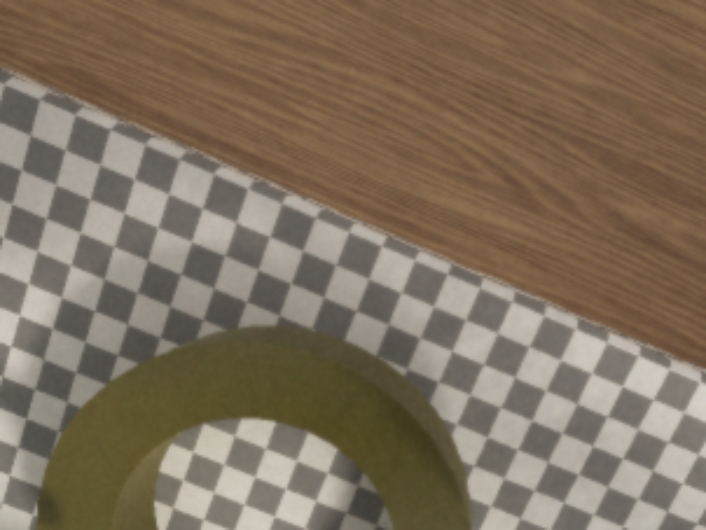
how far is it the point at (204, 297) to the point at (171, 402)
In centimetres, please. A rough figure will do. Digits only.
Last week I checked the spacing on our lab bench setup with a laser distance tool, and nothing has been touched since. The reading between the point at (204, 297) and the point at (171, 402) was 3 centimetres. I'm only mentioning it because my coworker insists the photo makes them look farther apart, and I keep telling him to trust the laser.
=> 3
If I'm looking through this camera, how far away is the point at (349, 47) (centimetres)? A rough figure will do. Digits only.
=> 90
